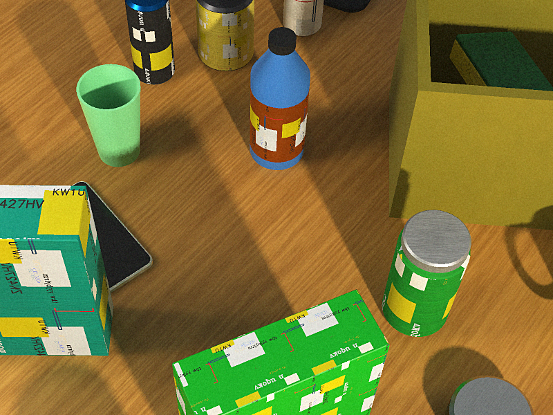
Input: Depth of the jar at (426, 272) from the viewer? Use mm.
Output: It's 893 mm away.
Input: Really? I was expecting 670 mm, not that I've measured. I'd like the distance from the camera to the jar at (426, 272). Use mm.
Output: Close to 893 mm.
